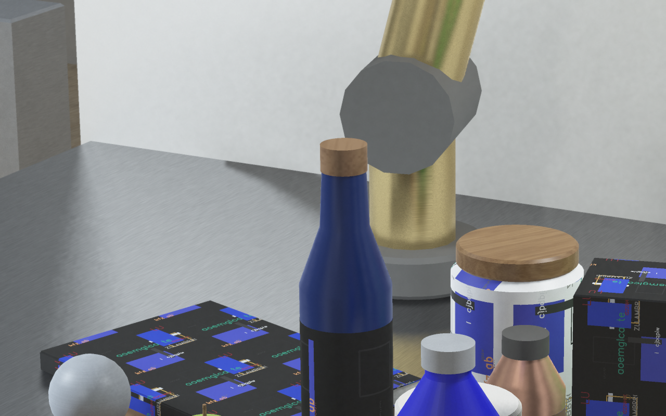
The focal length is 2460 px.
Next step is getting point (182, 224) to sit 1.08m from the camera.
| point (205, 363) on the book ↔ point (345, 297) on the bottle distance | 0.27m |
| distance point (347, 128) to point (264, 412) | 0.33m |
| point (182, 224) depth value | 2.17m |
